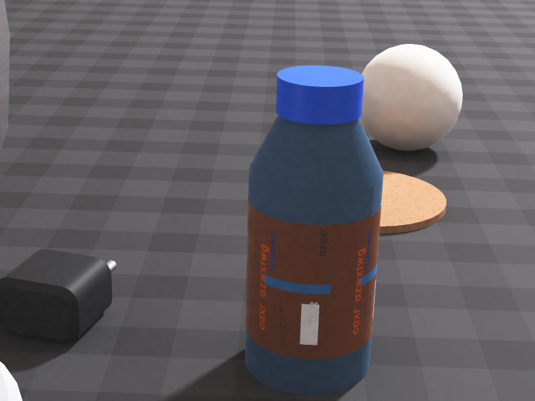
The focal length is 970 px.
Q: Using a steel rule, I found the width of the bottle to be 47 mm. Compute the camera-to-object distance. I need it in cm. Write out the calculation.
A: Real size = 4.7 cm (from the question)
Edge pixels: (247, 228), (379, 231)
Size in pixels = √((379 - 247)² + (231 - 228)²) = 132 px
Depth = focal length × real size / size in pixels = 970 × 4.7 / 132 = 34.5 cm
